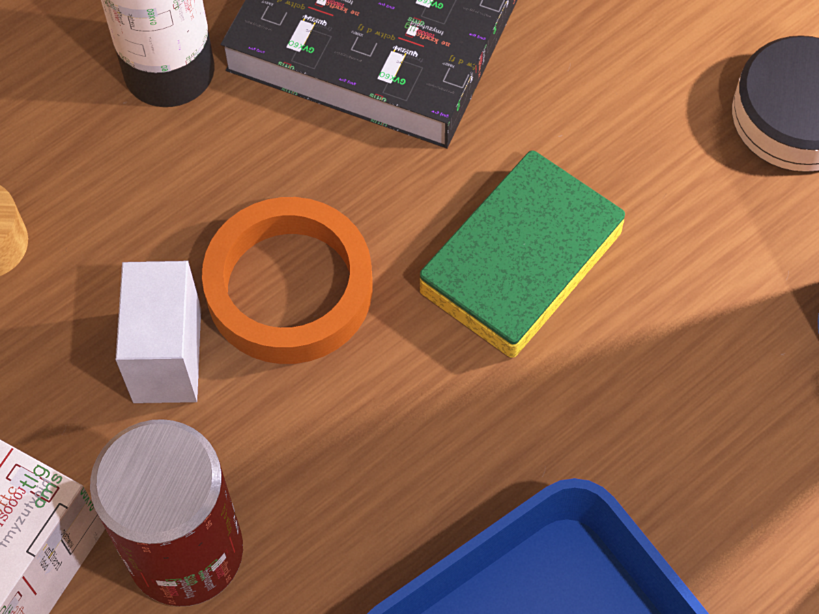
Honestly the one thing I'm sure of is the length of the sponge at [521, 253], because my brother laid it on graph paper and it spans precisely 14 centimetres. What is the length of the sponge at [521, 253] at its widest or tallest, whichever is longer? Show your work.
Real span ≈ 14.0 cm (as stated)
Answer: 14.0 cm
